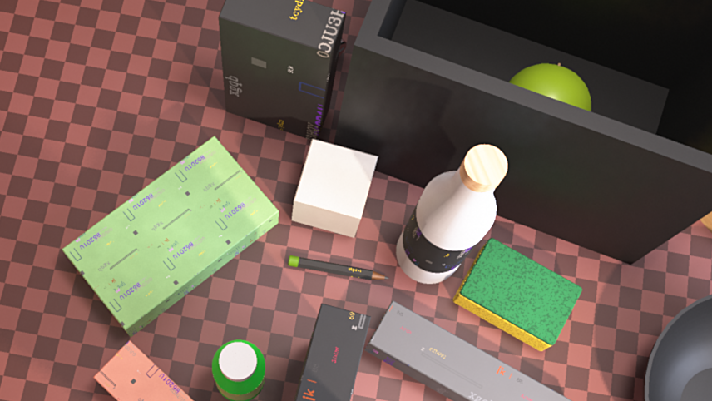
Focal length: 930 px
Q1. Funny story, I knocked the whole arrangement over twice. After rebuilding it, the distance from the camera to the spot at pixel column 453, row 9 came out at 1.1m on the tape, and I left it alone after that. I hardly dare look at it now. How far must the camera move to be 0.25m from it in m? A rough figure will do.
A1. 0.85m

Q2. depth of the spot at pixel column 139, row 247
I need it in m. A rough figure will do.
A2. Approximately 0.94m

